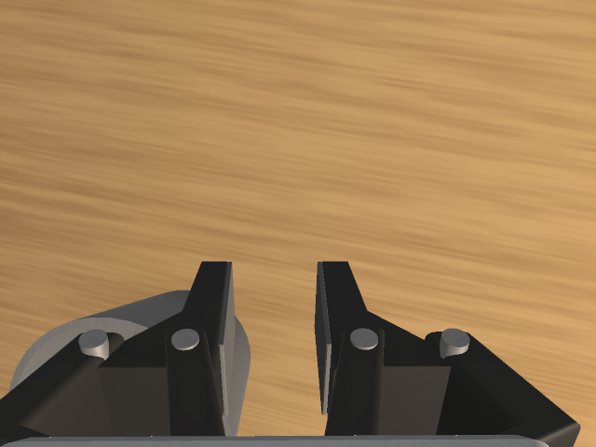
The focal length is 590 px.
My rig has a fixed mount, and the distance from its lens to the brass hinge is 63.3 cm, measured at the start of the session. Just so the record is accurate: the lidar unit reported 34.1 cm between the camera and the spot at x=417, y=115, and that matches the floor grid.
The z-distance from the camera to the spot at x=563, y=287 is 34.5 cm.
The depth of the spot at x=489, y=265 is 35 cm.
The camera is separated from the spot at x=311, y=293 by 37.3 cm.
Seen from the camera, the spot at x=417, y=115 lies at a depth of 34.1 cm.
